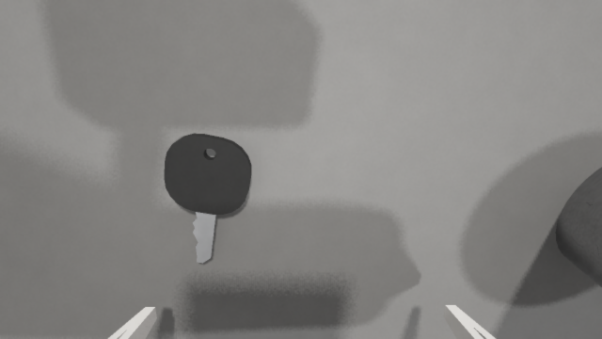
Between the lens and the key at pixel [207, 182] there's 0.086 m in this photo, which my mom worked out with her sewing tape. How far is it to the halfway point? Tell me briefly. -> That would be 0.043 m.
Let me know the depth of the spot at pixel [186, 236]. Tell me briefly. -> The range from the camera to the spot at pixel [186, 236] is 0.097 m.
